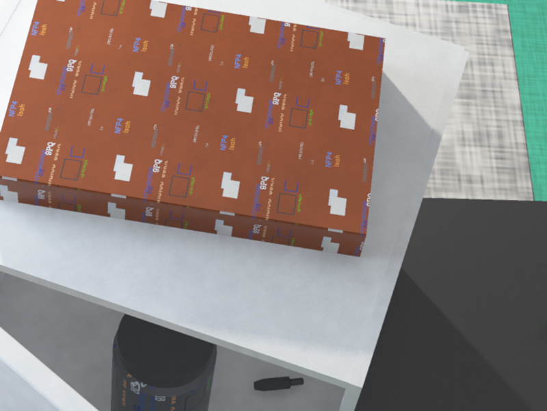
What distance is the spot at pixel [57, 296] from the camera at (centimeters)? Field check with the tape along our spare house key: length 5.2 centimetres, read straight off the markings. 112 centimetres
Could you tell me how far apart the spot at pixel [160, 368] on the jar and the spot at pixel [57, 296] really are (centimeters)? 21.4 centimetres
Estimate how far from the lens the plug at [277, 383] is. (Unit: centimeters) 108.9 centimetres
